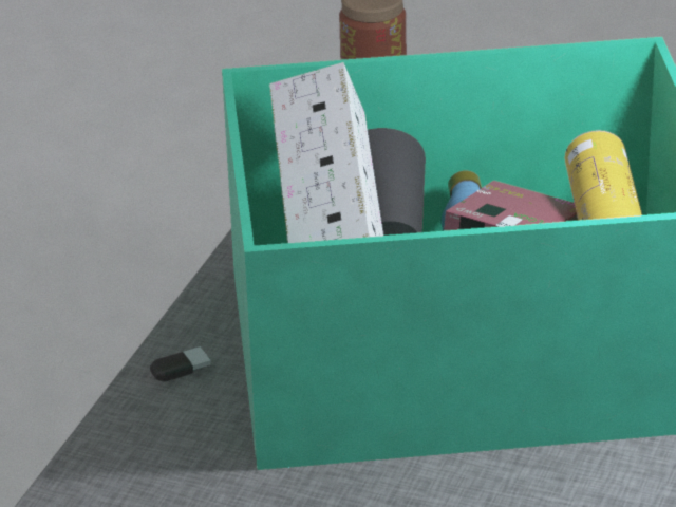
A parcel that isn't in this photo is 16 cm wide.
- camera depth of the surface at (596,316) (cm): 195
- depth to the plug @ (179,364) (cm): 211
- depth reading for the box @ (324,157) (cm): 199
